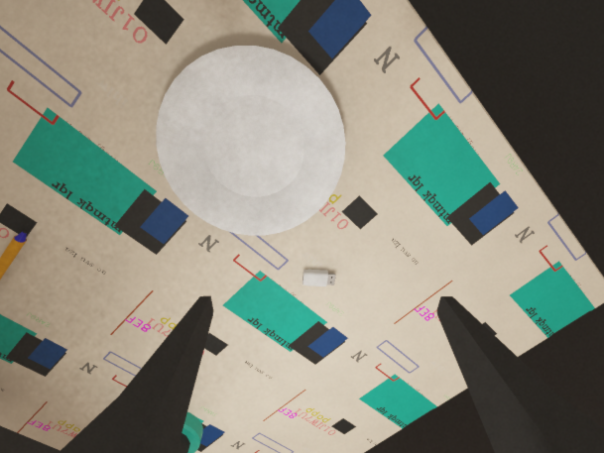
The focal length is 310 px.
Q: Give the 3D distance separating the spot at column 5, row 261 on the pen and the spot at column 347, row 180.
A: Roughly 35cm.
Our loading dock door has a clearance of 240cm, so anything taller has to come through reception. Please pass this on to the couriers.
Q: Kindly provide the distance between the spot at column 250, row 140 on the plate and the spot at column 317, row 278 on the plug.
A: Roughly 16cm.
